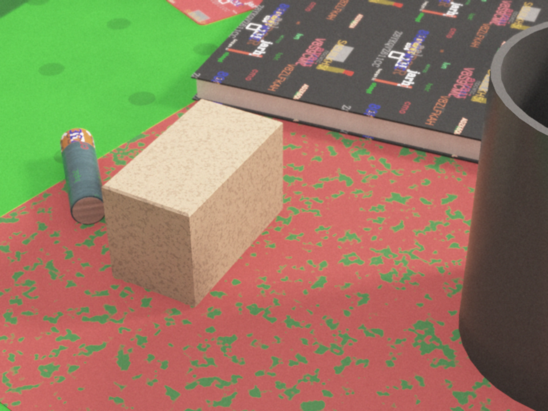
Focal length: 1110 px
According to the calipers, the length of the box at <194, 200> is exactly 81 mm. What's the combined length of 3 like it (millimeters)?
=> 243
